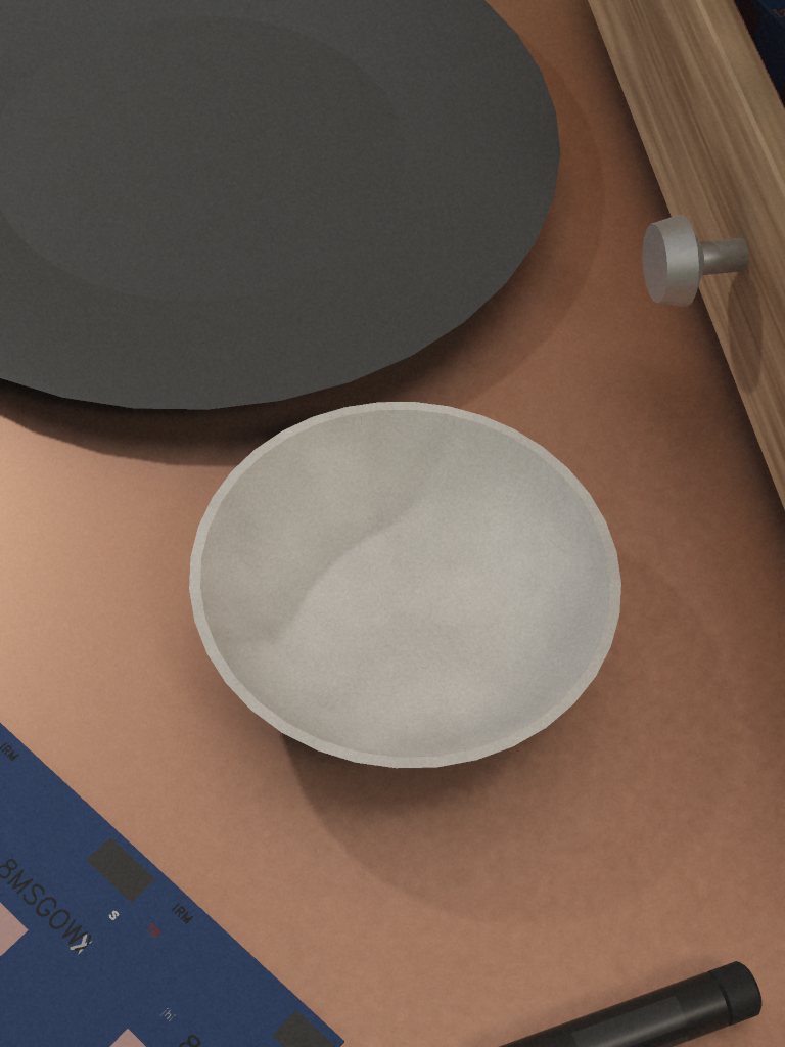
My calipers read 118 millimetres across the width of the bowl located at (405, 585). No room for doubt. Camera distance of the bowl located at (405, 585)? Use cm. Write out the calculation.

True span = 11.8 cm (from the question)
Edge pixels: (189, 584), (620, 584)
Span in pixels = 620 - 189 = 431 px
Focal length ≈ 1490 px
Depth = focal length · true span / span in pixels = 1490 · 11.8 / 431 = 40.8 cm
